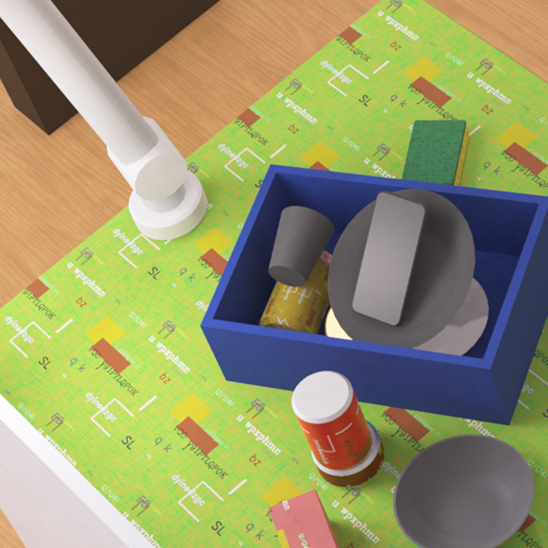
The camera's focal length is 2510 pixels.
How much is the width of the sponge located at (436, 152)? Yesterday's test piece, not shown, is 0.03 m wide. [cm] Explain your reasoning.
Distance ~ 330.9 cm
Opposite edges: (409, 144), (464, 155)
Size in pixels = sqrt((464 - 409)**2 + (155 - 144)**2) = 56 px
True size = distance * size in pixels / focal length = 330.9 * 56 / 2510 = 7.4 cm
